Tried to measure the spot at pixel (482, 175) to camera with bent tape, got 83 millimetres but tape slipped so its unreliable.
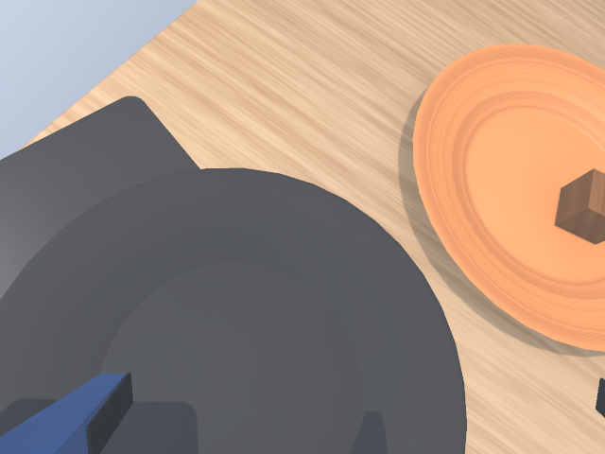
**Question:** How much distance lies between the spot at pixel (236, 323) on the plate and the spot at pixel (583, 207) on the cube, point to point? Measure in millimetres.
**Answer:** 214 millimetres.

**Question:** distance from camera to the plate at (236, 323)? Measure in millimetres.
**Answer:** 233 millimetres.

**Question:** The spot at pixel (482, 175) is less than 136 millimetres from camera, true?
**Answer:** No.

